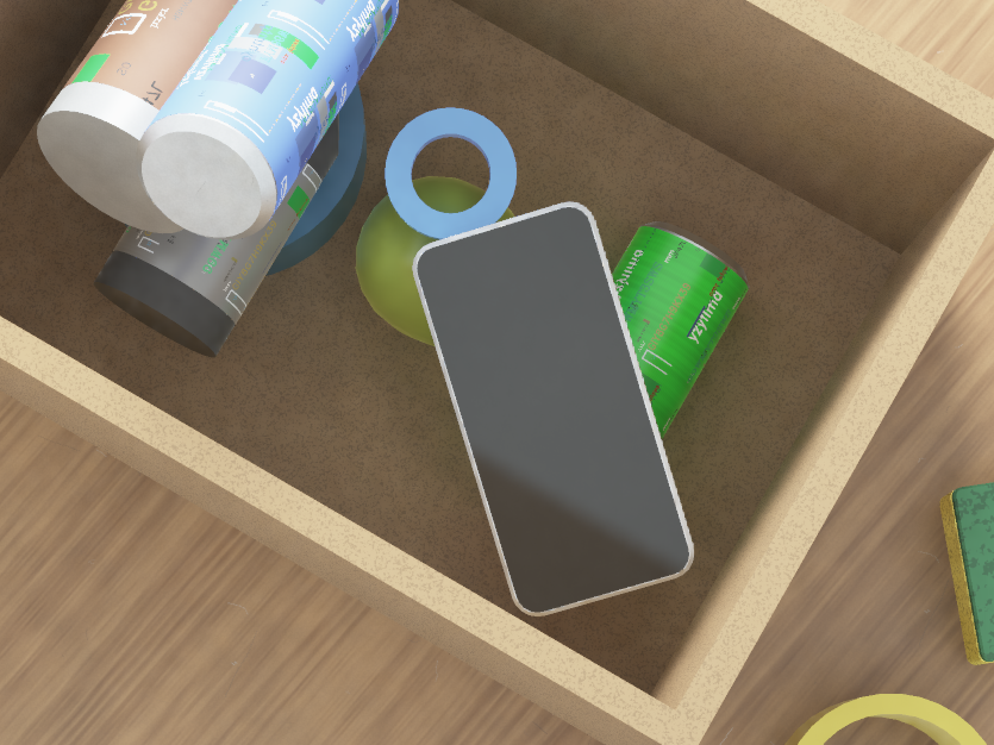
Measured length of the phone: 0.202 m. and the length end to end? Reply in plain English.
The span of the phone along its longest direction is 0.202 m.
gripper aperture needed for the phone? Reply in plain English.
The width across the phone works out to 0.097 m.
